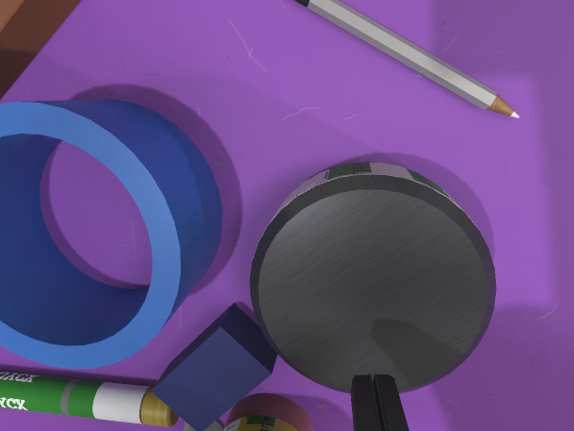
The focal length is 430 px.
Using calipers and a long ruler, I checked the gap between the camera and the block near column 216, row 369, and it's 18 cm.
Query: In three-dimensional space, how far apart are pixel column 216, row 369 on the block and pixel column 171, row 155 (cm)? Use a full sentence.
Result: As the crow flies, pixel column 216, row 369 on the block to pixel column 171, row 155 is 9 cm.
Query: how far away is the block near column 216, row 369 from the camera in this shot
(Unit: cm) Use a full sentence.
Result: Along the camera's viewing axis, the block near column 216, row 369 is 18 cm out.
